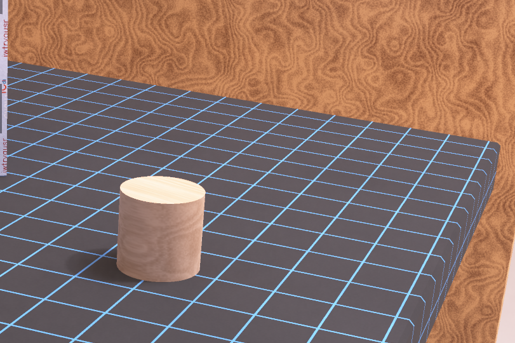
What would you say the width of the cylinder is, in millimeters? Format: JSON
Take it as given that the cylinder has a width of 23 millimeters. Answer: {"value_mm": 23}
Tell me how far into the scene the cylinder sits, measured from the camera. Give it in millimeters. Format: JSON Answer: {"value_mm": 303}
